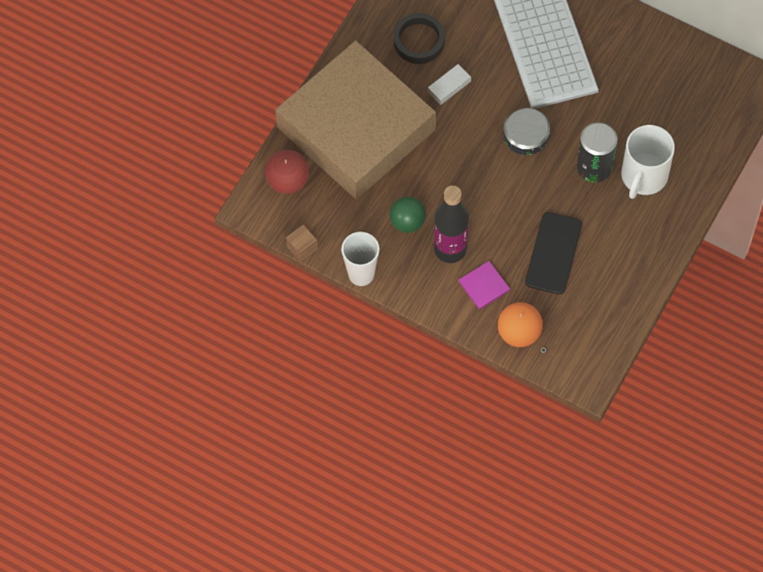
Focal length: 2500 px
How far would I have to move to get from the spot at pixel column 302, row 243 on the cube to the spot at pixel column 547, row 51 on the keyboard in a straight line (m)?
0.61 m

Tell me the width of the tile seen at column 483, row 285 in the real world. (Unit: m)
0.07 m

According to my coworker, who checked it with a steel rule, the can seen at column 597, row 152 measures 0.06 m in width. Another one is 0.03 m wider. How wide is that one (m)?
0.09 m

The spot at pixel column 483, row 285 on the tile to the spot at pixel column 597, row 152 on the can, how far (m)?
0.29 m

